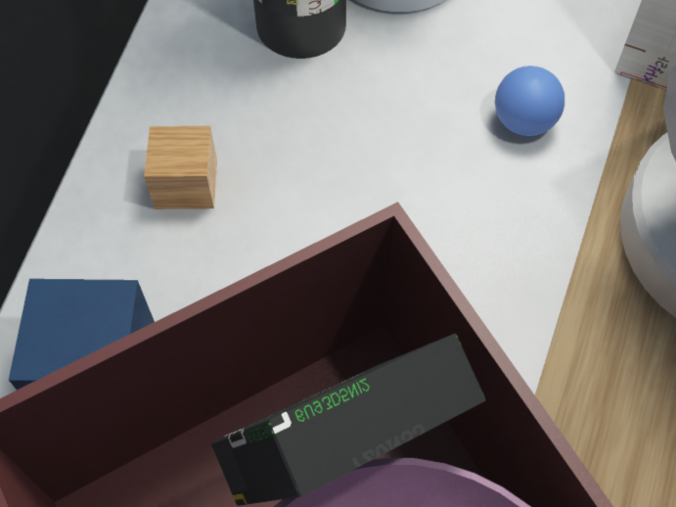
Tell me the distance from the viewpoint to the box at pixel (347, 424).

33.2 cm

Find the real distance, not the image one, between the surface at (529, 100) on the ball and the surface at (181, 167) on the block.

20.6 cm

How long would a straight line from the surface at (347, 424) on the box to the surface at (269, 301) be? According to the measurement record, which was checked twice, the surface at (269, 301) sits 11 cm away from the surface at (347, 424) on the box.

11 cm

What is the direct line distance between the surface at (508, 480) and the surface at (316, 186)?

22.3 cm

